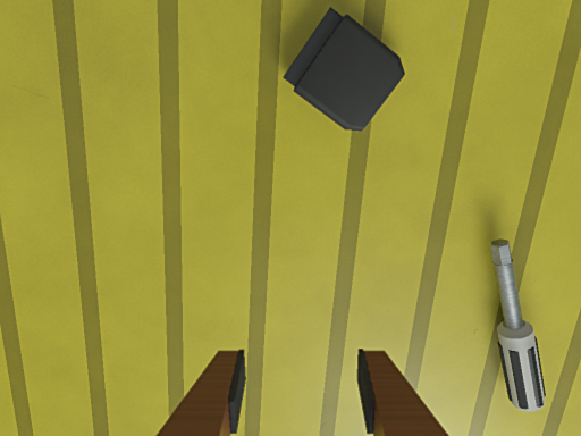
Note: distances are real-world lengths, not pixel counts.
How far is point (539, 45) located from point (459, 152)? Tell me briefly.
It's about 5.3 cm.
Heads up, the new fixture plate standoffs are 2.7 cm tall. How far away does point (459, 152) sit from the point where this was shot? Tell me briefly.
The depth is 19.8 cm.
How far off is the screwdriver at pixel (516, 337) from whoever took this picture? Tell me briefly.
Estimated at 21 cm.
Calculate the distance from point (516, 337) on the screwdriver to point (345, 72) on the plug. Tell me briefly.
Close to 14.7 cm.
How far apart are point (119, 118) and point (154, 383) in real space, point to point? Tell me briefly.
Straight line: 13.8 cm.
